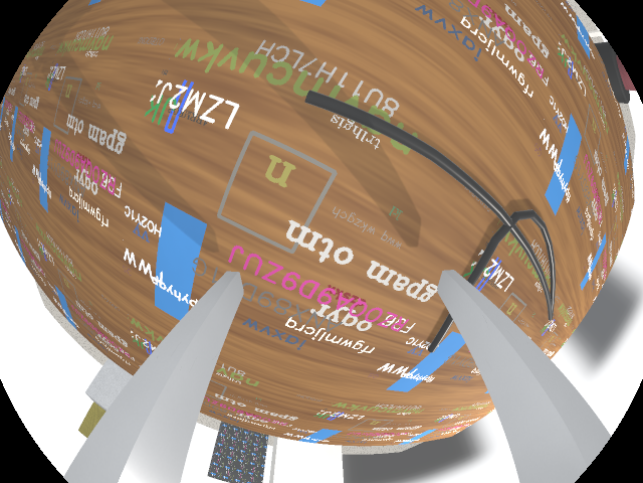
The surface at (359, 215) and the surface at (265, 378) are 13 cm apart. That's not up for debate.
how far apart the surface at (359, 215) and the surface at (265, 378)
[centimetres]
13
